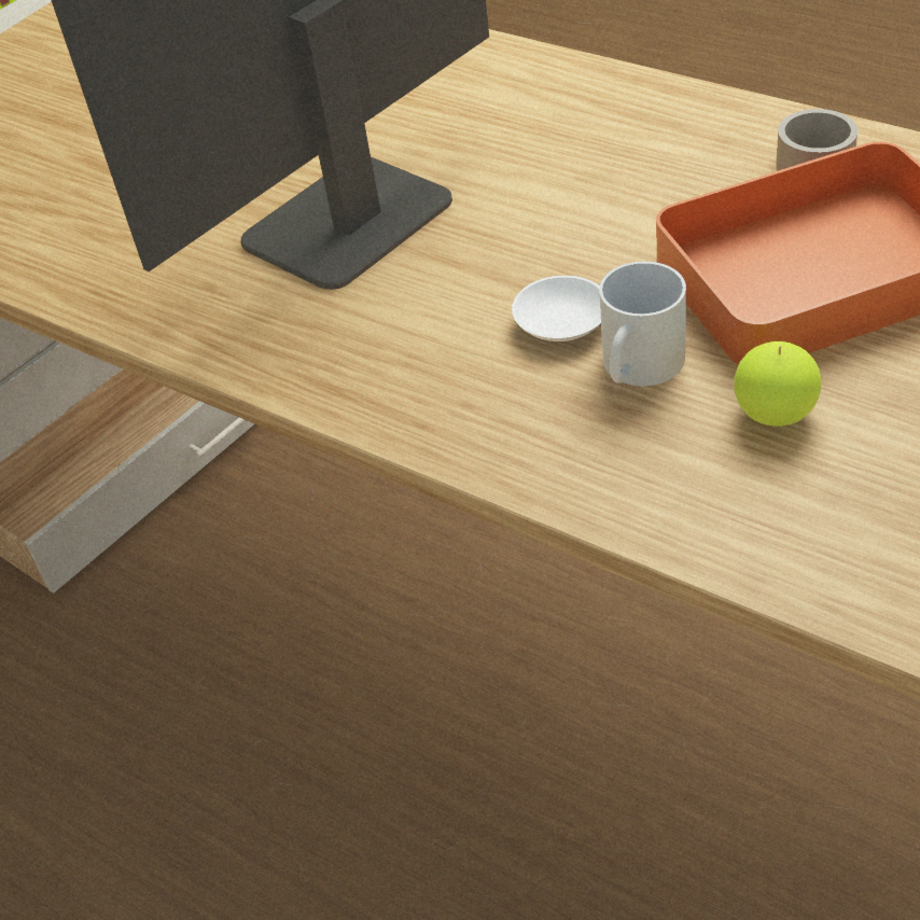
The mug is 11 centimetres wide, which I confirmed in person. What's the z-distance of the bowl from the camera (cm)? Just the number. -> 202
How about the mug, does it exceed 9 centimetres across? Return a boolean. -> True
